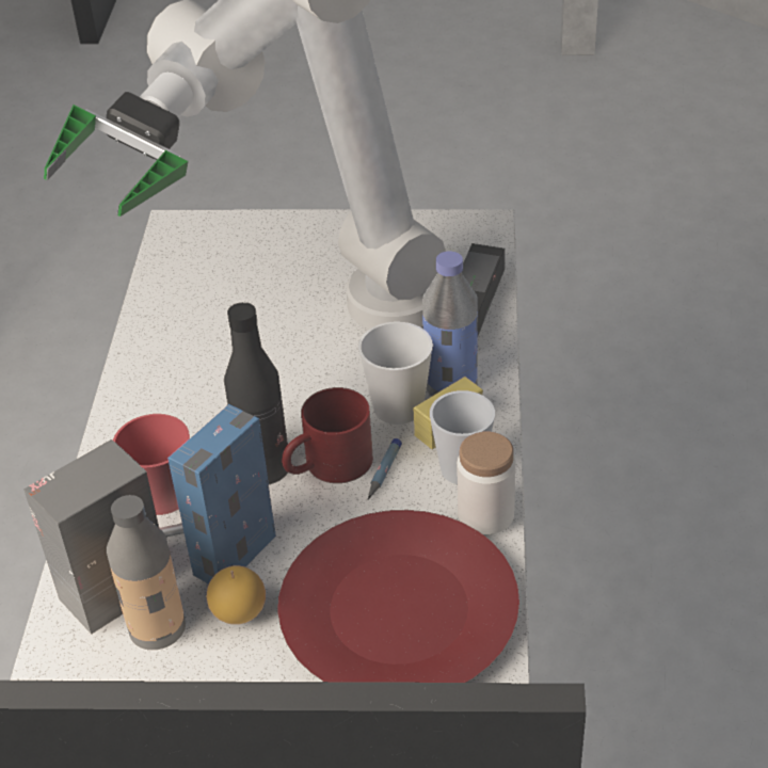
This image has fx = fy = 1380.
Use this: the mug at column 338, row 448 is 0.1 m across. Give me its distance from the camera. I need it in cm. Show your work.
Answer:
True size = 10.0 cm (given)
Edge pixels: (302, 427), (371, 443)
Apparent size = √((371 − 302)² + (443 − 427)²) = 71 px
Distance from the camera = focal length × true size / apparent size = 1380 × 10.0 / 71 = 194.4 cm
